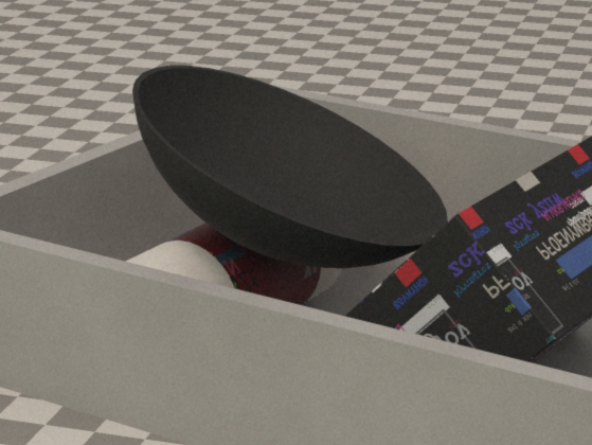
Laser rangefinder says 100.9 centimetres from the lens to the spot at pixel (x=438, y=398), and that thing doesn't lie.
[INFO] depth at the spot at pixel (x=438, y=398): 100.9 centimetres.
